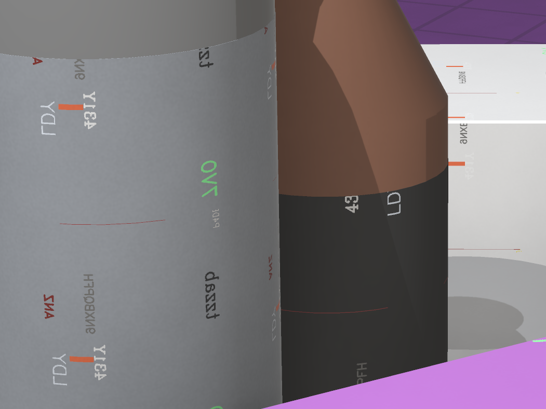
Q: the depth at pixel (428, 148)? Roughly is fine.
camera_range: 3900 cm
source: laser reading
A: Roughly 63 cm. The 3900 cm figure must have the wrong number or unit.
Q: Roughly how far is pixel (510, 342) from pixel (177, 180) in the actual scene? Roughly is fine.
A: ~17 cm
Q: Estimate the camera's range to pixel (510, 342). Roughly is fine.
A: ~70 cm
